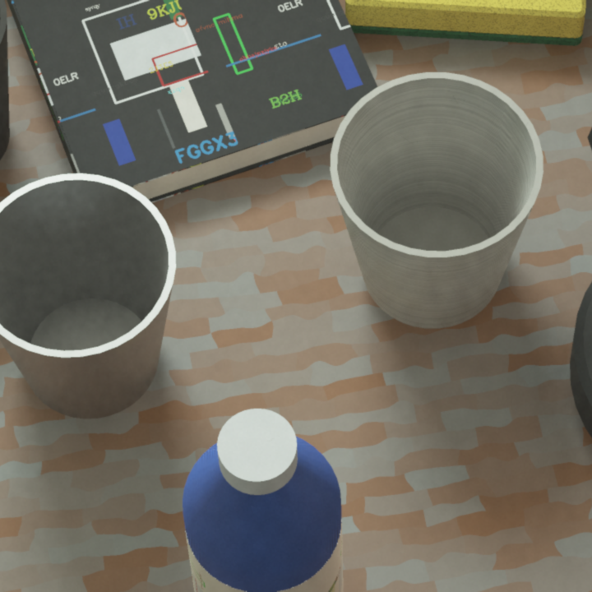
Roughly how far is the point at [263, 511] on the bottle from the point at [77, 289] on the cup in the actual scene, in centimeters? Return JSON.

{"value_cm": 24.1}

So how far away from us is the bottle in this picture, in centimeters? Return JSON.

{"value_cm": 108.1}

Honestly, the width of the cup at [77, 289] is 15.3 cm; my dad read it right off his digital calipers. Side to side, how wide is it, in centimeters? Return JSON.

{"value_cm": 15.3}

